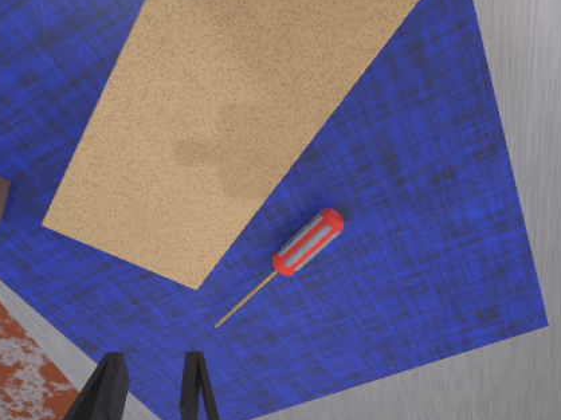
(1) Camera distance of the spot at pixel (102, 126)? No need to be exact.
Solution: Around 23 cm.
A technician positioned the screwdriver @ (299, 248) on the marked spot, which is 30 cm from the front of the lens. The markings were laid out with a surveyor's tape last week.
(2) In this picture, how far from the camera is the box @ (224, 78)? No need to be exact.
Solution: The camera is 22 cm from the box @ (224, 78).
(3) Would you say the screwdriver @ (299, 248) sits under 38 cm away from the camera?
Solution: yes
